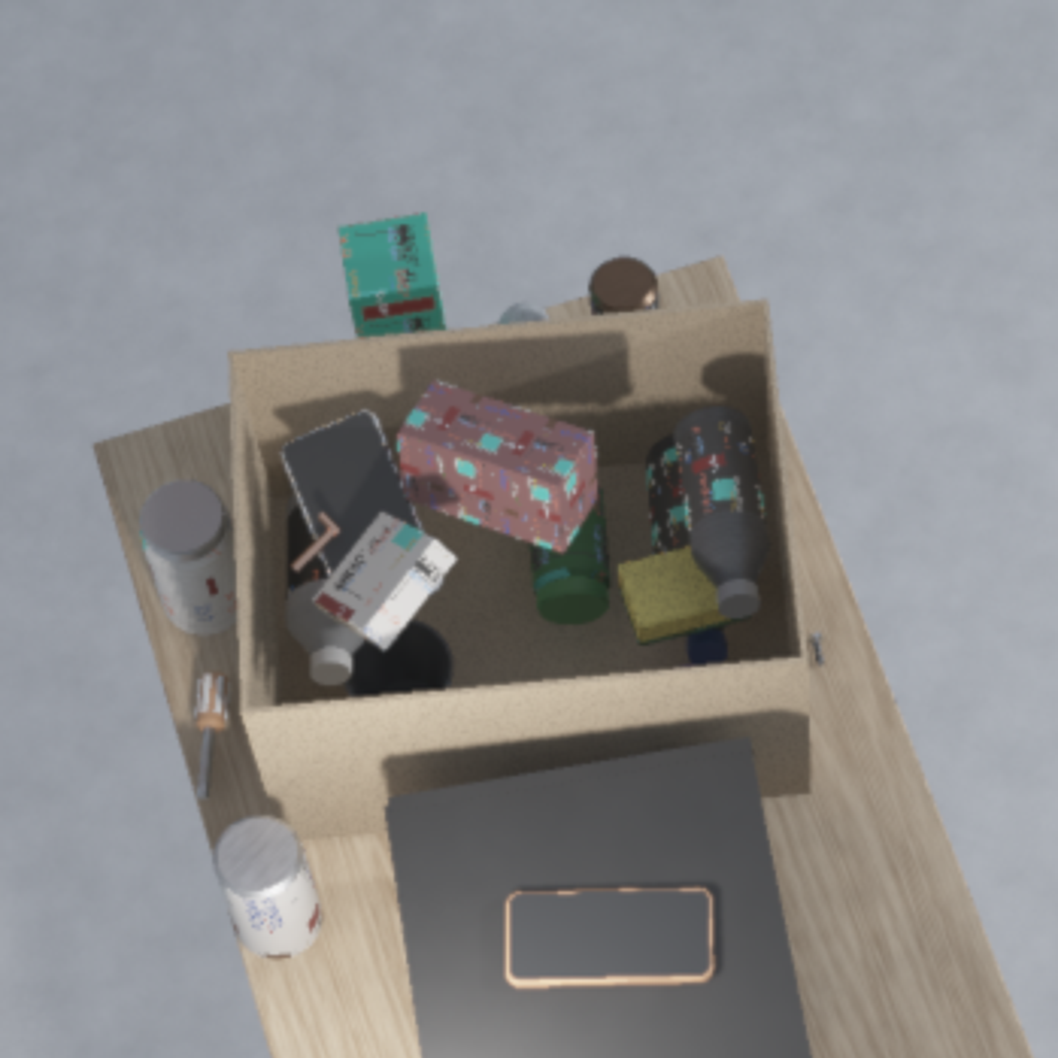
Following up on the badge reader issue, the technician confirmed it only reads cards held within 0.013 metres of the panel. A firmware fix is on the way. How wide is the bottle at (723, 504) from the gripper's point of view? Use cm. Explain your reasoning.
Distance ≈ 285.4 cm
Edge pixels: (686, 518), (761, 506)
Size in pixels = √((761 - 686)² + (518 - 506)²) = 76 px
Focal length ≈ 3930 px
Actual size = distance · size in pixels / focal length = 285.4 · 76 / 3930 = 5.5 cm
